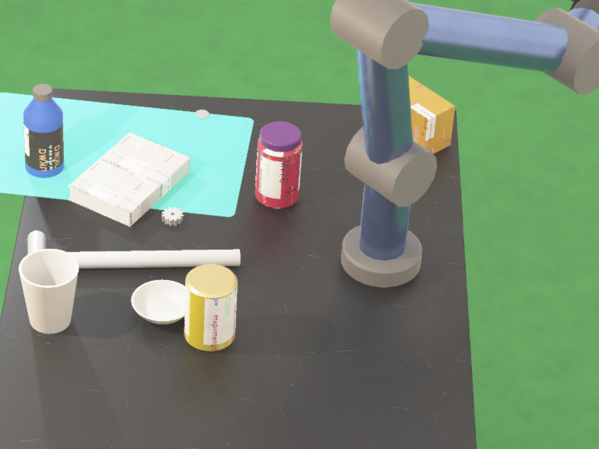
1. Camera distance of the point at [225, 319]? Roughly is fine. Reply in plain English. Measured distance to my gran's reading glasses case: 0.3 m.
The camera is separated from the point at [225, 319] by 3 m.
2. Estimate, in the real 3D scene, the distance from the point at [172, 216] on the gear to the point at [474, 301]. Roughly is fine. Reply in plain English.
Going straight from the point at [172, 216] on the gear to the point at [474, 301] covers 1.2 m.
